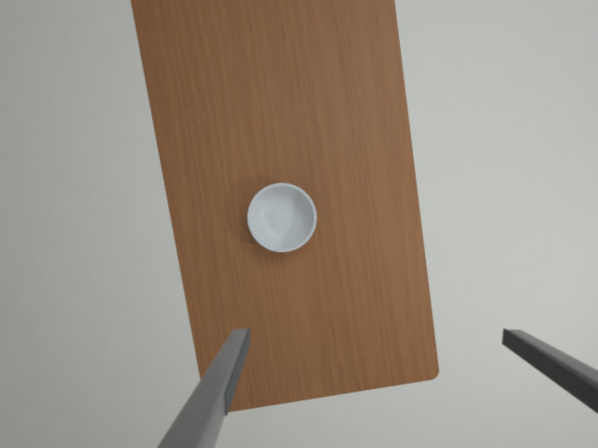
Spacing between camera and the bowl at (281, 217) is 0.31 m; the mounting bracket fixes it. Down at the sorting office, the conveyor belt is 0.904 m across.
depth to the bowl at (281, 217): 0.31 m.
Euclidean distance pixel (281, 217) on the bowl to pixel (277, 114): 0.123 m.
